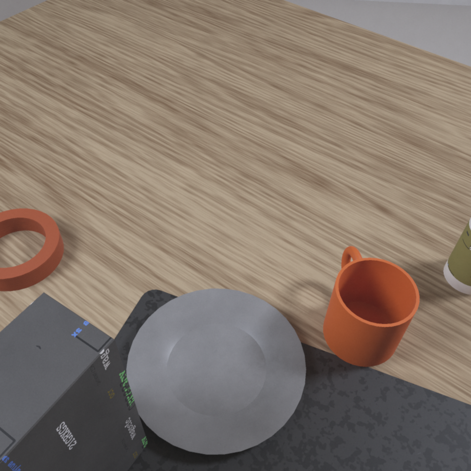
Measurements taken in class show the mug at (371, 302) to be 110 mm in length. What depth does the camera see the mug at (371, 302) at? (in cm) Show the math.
Real size ≈ 11.0 cm (from the question)
Edge pixels: (346, 361), (388, 261)
Size in pixels = √((388 − 346)² + (361 − 261)²) = 108 px
Focal length ≈ 520 px
Depth = focal length × real size / size in pixels = 520 × 11.0 / 108 = 53.0 cm
